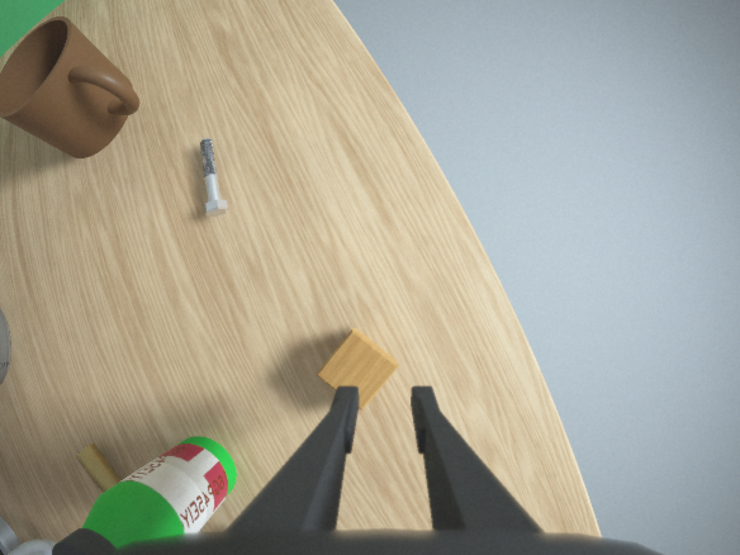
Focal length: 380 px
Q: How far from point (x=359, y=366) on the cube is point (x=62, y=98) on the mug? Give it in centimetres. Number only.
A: 23.2
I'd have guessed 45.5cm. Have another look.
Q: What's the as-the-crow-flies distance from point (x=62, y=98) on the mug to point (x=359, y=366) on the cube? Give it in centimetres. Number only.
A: 23.2
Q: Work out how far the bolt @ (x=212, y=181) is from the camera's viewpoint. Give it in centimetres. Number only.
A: 20.6
